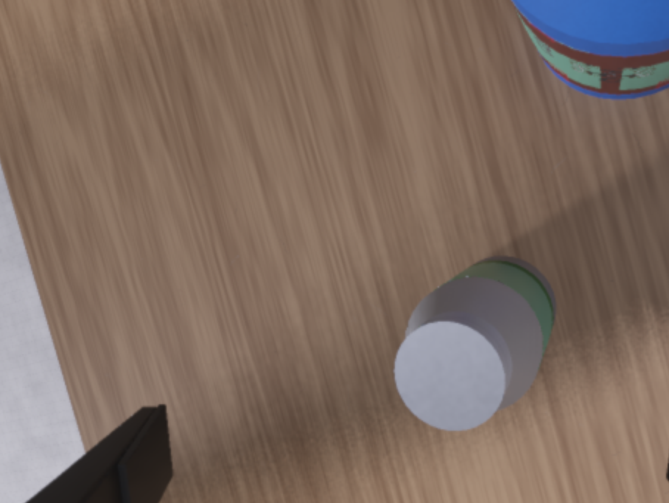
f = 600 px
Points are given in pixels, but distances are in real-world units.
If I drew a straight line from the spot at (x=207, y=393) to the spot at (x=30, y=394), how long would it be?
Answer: about 119.7 cm
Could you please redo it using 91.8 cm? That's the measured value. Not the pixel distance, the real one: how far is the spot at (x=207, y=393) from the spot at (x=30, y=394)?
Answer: 91.8 cm
